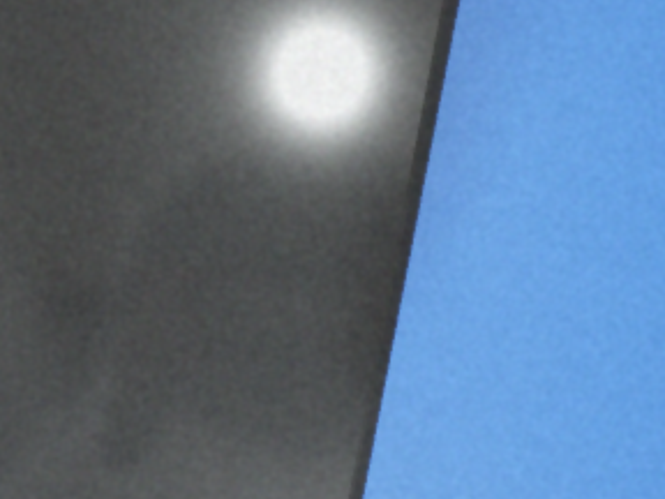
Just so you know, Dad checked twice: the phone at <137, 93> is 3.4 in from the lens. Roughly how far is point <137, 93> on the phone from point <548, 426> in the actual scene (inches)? 2.6 in
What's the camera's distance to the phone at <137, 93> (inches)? 3.4 in
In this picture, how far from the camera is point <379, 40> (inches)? 3.3 in
